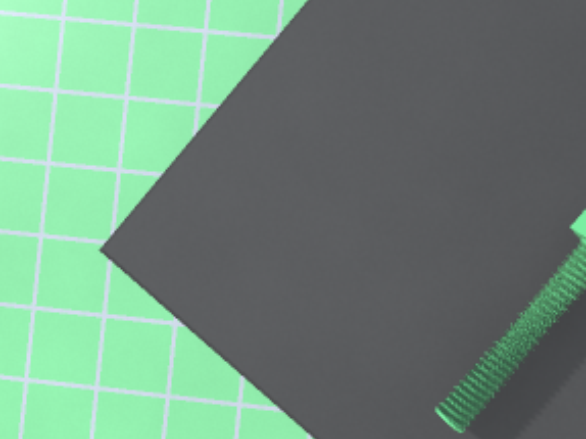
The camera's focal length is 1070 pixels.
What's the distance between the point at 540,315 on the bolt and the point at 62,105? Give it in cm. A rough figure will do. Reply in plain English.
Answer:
The straight-line distance between the point at 540,315 on the bolt and the point at 62,105 is 16cm.
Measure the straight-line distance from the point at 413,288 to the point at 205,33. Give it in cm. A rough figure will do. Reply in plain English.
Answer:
In the real scene, the point at 413,288 and the point at 205,33 are separated by 12cm, point to point.
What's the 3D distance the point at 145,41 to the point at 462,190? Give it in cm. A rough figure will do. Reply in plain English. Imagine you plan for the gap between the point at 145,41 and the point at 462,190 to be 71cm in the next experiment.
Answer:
Measured in 3D, the distance from the point at 145,41 to the point at 462,190 is 13cm.
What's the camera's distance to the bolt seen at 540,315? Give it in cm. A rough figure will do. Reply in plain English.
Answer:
The scene depth at the bolt seen at 540,315 is 16cm.
